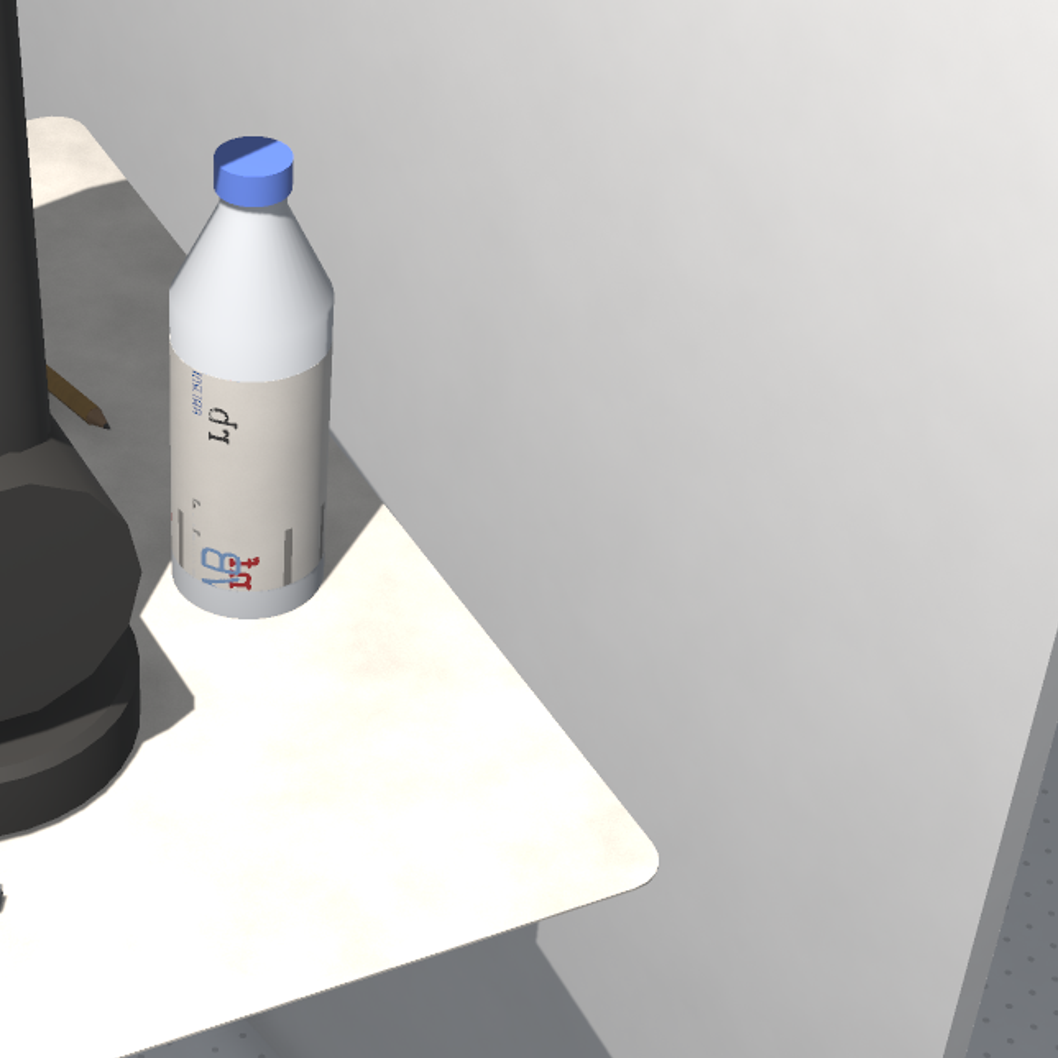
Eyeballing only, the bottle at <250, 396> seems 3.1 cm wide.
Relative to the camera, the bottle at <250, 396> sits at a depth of 105.6 cm.
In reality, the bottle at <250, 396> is 6.3 cm wide.
